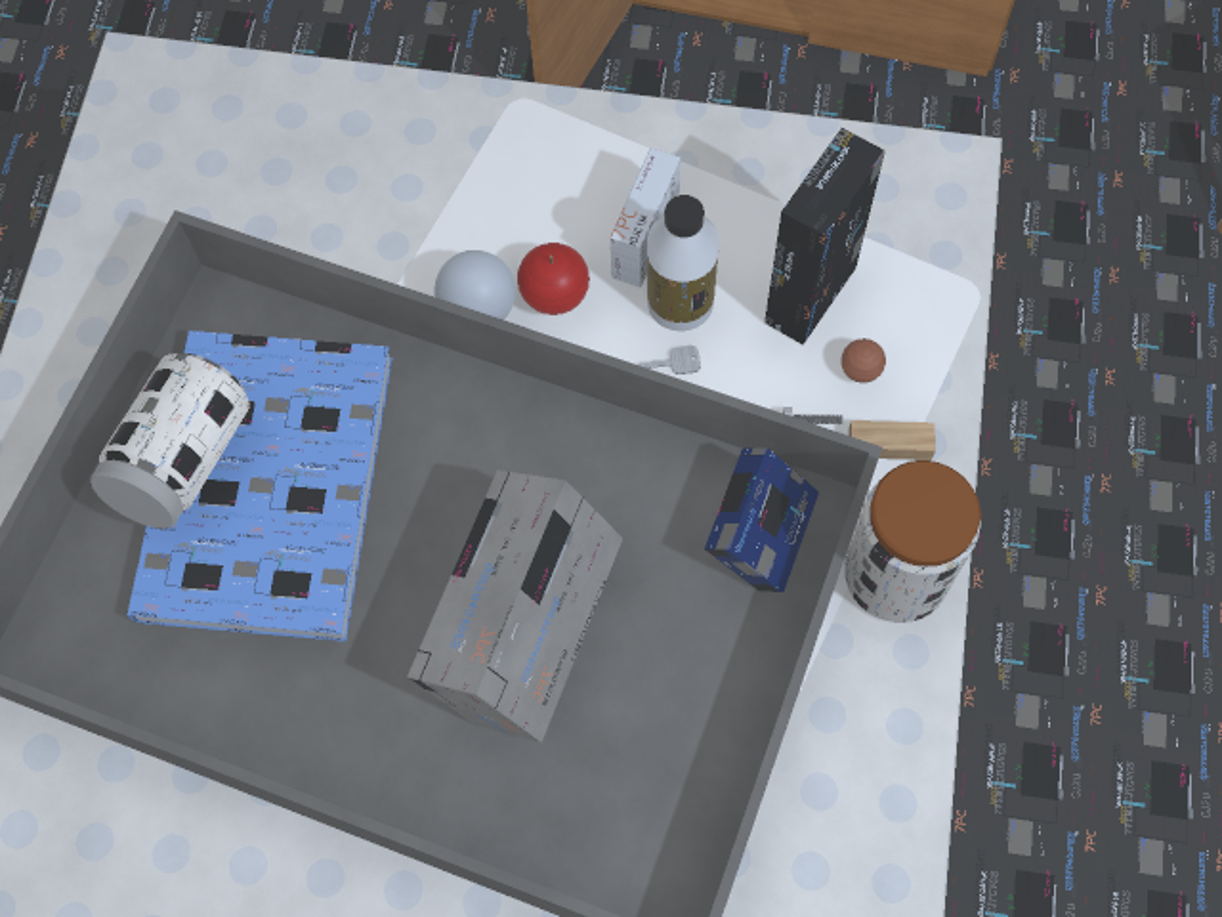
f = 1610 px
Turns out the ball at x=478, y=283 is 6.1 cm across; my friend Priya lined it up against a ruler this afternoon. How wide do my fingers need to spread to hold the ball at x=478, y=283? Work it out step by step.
Physical span ≈ 6.1 cm (as stated)
So the width is 6.1 cm.
